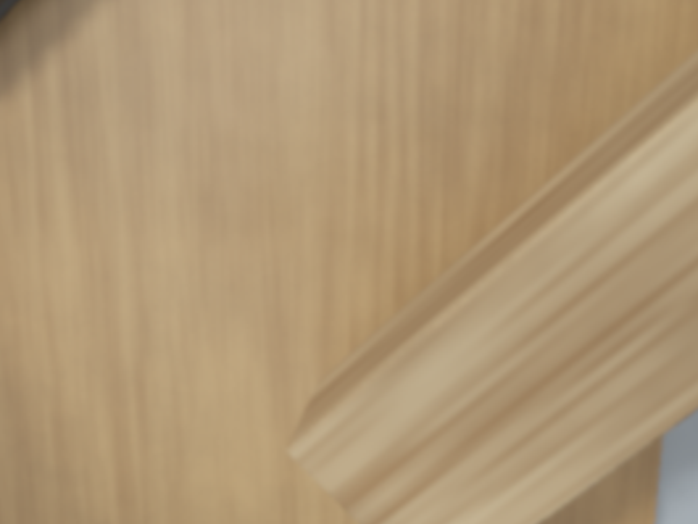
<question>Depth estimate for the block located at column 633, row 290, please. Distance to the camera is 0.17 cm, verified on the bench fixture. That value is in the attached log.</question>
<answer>Roughly 16.5 cm. The 0.17 cm figure must have the wrong number or unit.</answer>
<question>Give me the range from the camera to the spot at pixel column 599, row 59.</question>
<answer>18.5 cm</answer>
